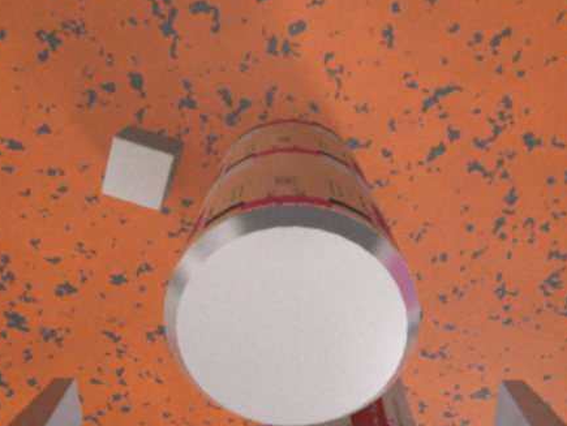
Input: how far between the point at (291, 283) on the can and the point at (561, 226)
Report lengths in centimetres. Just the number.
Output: 18
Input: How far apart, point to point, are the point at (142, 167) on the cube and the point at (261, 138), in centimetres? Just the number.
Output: 5.3
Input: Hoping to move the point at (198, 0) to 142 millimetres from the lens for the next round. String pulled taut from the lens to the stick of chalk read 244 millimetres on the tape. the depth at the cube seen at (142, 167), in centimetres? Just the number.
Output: 22
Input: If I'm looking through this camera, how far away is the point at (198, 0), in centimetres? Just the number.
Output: 22.1
